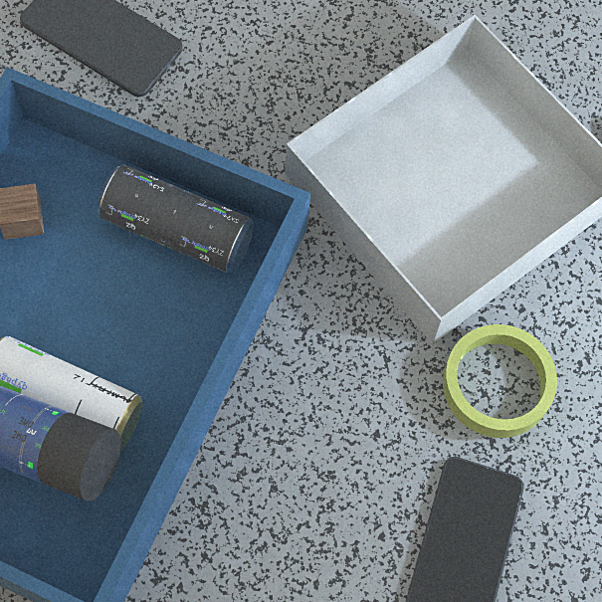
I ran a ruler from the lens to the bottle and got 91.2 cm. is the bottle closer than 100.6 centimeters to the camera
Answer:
Yes
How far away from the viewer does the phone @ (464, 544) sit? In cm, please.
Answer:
95.1 centimeters
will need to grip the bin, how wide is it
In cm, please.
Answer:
19.3 centimeters
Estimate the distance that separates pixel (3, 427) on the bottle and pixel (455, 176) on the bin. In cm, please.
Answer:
39 centimeters
